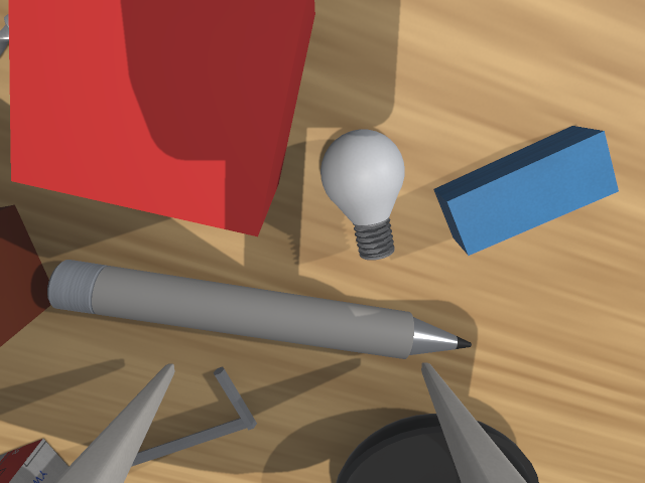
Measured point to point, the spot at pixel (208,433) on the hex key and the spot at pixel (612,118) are 188 millimeters apart.
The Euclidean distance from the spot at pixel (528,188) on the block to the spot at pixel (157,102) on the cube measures 104 millimeters.
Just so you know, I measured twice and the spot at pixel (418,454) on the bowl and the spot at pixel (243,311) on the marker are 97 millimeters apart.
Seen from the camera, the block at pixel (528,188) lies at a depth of 118 millimeters.
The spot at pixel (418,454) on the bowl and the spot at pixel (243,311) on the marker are 97 millimeters apart.
